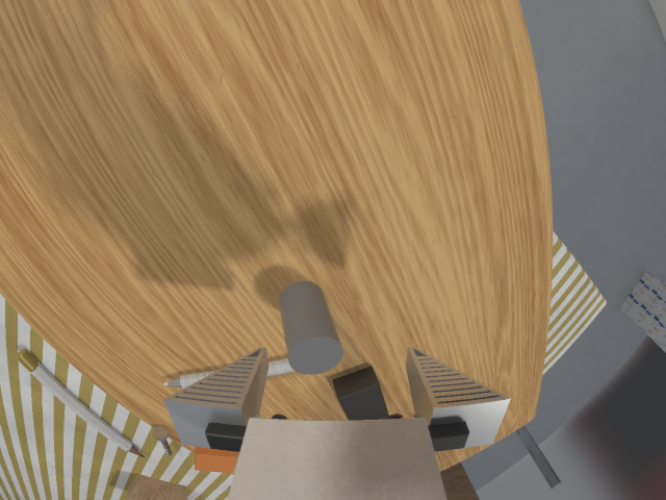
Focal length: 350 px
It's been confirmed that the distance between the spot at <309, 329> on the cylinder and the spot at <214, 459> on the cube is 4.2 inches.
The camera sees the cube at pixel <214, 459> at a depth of 5.8 inches.
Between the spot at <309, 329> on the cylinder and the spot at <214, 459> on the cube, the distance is 4.2 inches.
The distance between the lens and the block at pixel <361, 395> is 6.1 inches.
